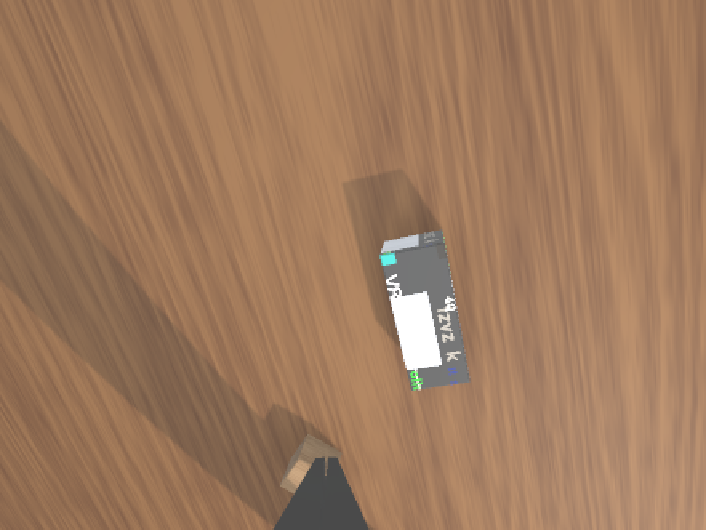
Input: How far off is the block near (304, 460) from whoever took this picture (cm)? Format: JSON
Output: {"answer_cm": 38.4}
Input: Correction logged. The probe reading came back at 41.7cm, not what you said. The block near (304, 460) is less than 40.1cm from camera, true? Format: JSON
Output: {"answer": false}
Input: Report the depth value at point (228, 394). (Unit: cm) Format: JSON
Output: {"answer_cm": 45.2}
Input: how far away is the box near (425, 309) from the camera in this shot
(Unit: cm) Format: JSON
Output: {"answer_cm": 34.9}
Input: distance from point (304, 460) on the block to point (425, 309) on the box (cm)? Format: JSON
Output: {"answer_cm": 18.9}
